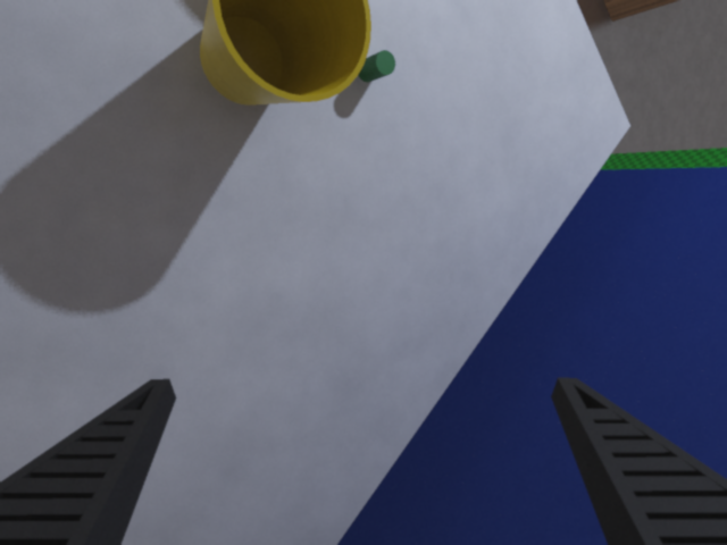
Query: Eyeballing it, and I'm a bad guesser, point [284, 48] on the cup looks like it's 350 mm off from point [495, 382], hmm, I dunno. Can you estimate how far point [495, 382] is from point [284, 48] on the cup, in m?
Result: 0.396 m.
